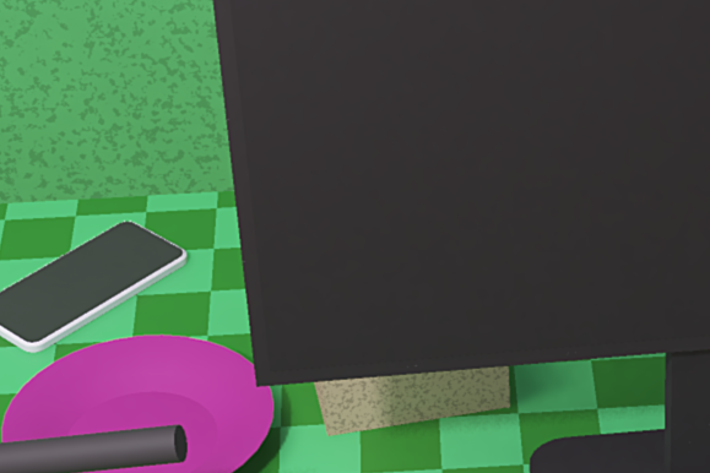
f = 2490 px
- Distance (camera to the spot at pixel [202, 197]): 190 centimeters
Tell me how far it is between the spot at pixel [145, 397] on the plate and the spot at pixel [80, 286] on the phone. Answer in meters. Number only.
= 0.14
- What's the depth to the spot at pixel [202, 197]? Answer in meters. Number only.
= 1.9
